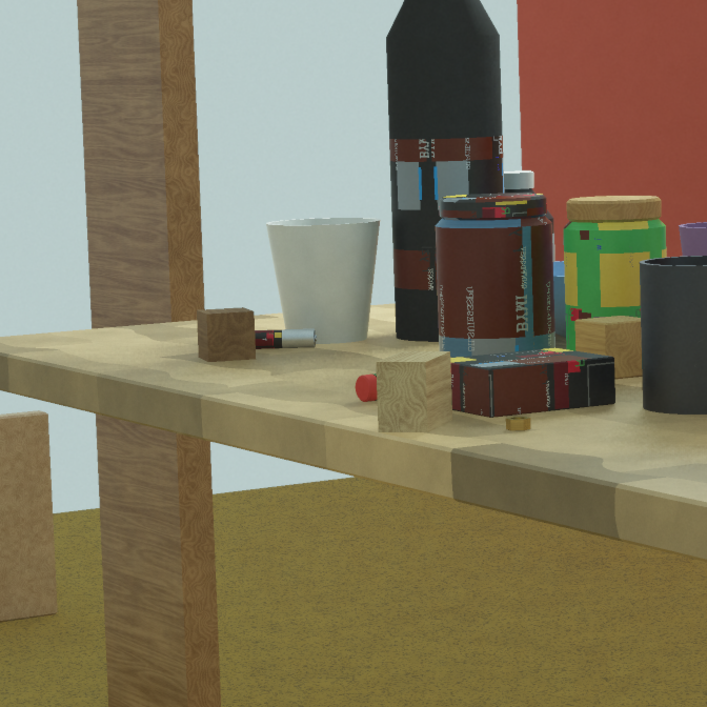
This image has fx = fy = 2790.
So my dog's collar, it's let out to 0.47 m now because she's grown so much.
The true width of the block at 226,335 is 0.04 m.
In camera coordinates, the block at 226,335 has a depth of 2.05 m.
